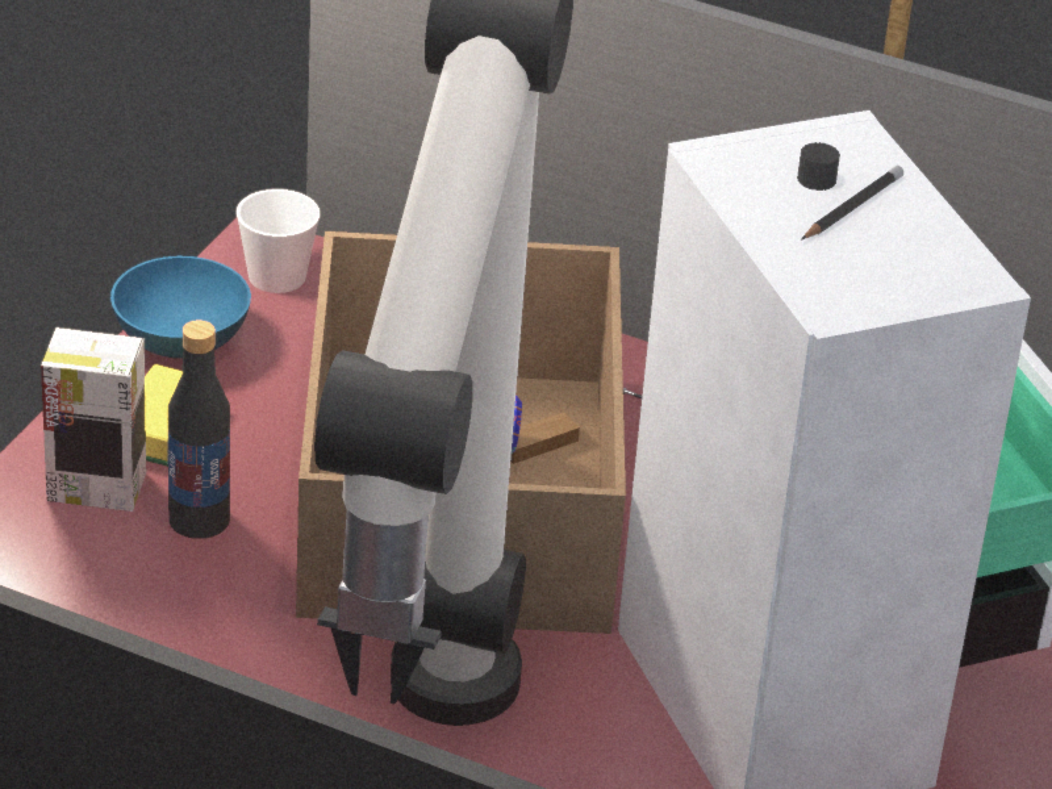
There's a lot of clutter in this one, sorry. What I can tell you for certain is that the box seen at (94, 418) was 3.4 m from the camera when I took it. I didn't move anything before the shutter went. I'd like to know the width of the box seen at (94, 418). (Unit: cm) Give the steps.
Distance from the camera = 340.0 cm (your figure)
Opposite edges: (44, 420), (145, 420)
Apparent size = 145 − 44 = 101 px
Focal length ≈ 3120 px
True size = distance from the camera × apparent size ÷ focal length = 340.0 × 101 ÷ 3120 = 11.0 cm
